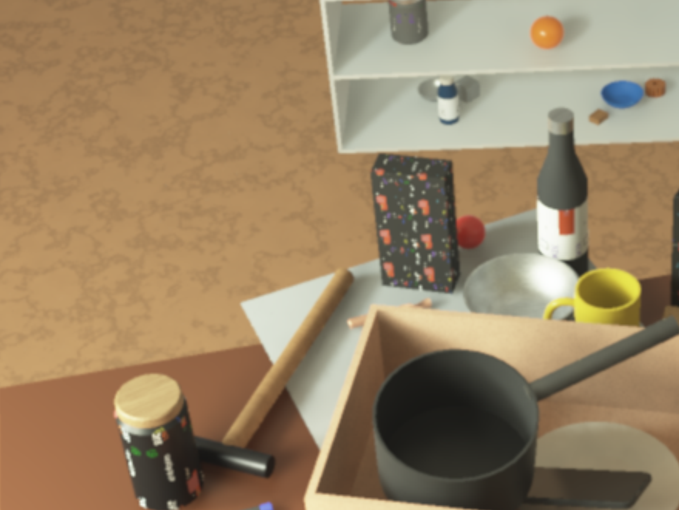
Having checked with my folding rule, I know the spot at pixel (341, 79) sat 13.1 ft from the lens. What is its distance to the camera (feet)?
13.1 ft
